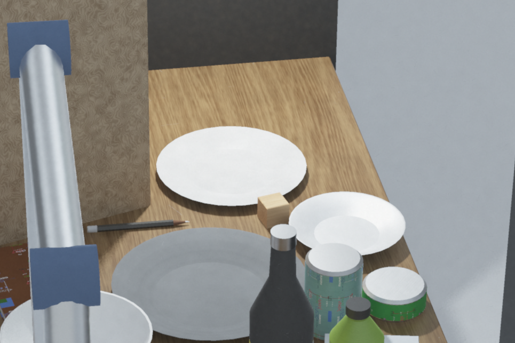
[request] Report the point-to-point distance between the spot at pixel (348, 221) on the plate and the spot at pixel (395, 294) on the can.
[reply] 23cm
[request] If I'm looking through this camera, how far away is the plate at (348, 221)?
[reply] 317cm
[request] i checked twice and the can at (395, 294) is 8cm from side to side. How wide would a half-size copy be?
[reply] 4cm
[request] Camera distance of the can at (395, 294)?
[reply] 282cm
